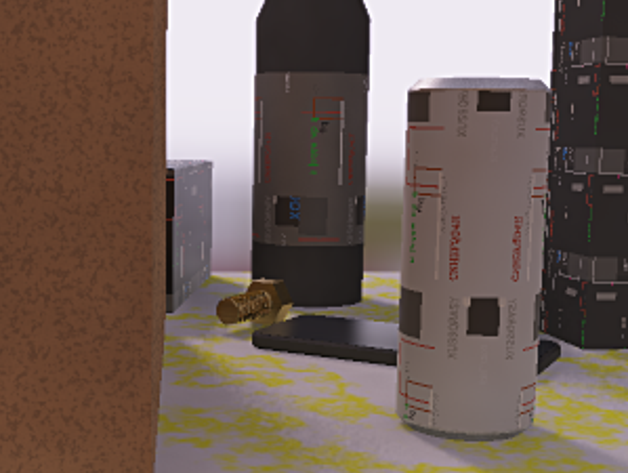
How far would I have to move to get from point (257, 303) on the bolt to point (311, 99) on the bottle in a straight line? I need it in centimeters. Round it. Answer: Around 15 cm
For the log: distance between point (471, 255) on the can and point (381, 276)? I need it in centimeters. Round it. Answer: Around 46 cm
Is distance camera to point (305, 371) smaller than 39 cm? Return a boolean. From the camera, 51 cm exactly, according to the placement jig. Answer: False
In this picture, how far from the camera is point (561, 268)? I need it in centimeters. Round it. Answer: Around 61 cm
